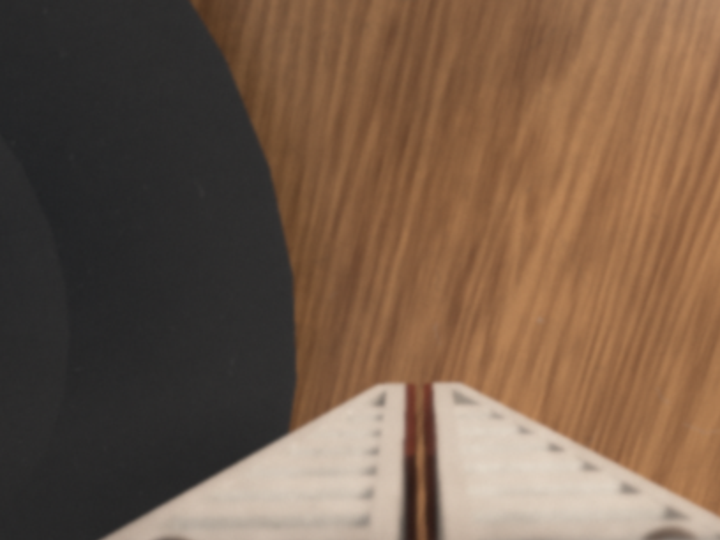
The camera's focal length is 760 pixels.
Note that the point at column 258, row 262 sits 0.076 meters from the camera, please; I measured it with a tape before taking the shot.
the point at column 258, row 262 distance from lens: 0.076 meters
